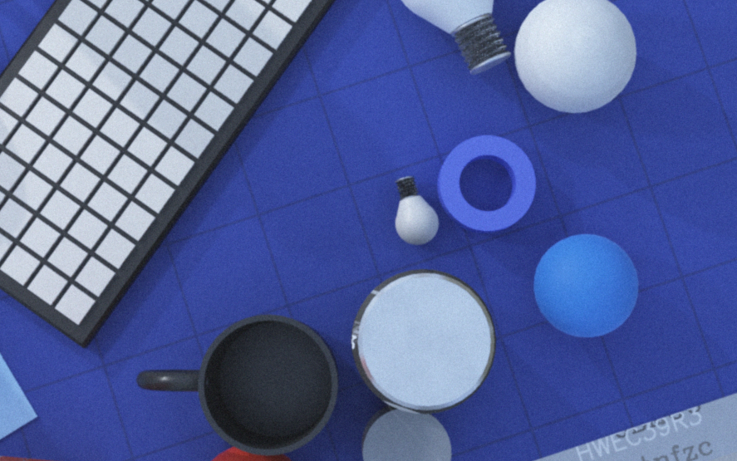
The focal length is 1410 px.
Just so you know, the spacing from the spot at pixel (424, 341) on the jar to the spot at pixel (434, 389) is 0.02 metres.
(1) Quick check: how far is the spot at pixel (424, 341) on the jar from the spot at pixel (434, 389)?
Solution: 0.02 metres
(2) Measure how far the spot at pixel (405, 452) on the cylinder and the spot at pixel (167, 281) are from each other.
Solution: ~0.151 metres
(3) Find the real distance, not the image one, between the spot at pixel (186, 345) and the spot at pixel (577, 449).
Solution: ~0.643 metres
